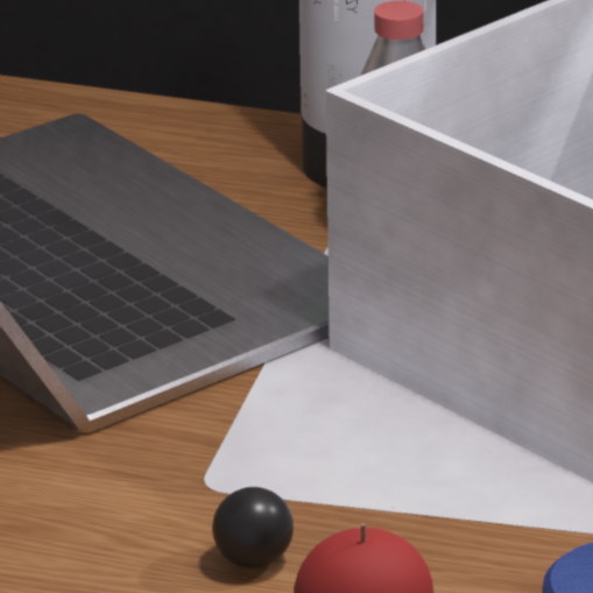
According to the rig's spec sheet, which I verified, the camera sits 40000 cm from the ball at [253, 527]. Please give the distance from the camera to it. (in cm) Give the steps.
40000 cm can't be right, so I'll go by the picture.
Physical span ~ 4.2 cm
Edge pixels: (223, 556), (281, 498)
Apparent span = sqrt((281 - 223)**2 + (556 - 498)**2) = 82 px
Focal length ~ 3190 px
Distance = focal length * physical span / apparent span = 3190 * 4.2 / 82 = 163.4 cm
